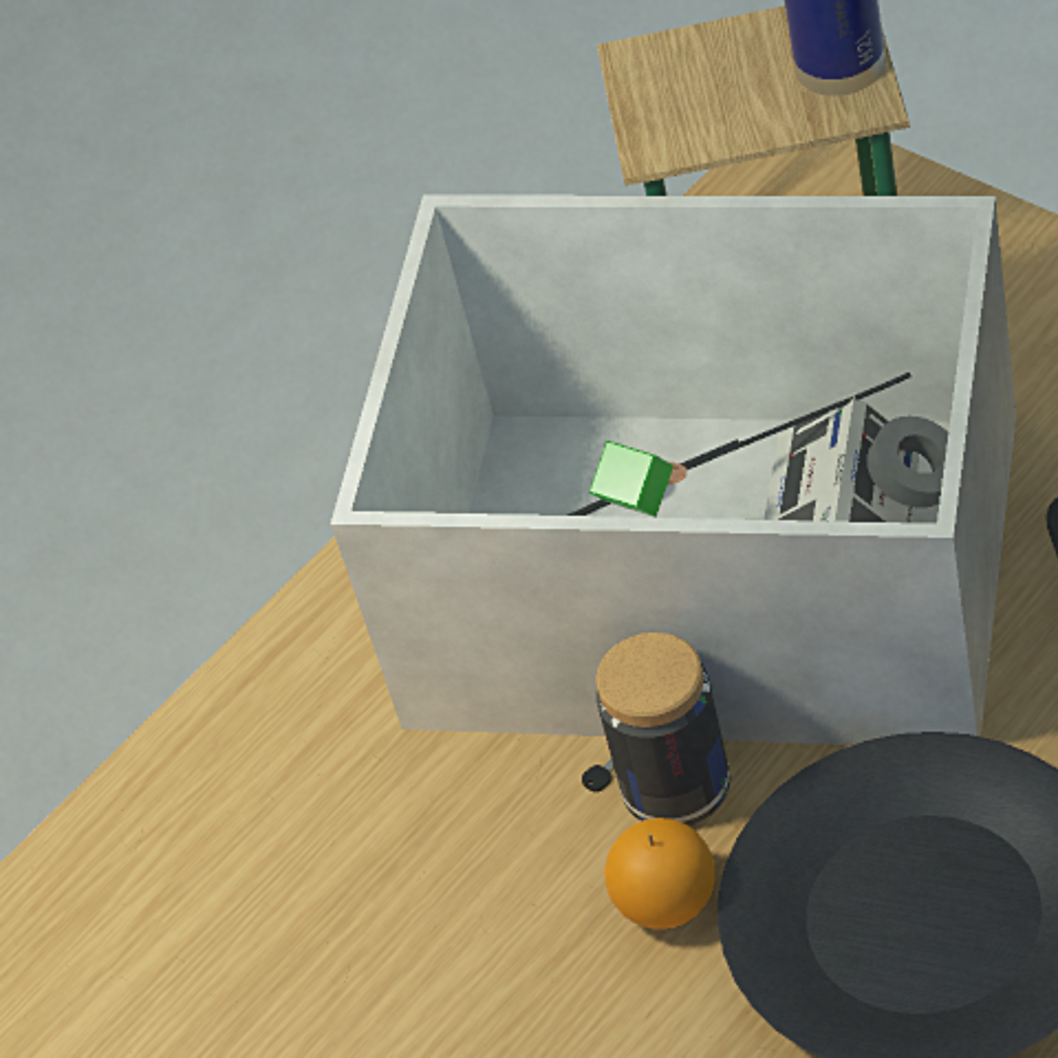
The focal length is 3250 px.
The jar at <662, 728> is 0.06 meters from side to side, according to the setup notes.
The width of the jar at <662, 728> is 0.06 meters.
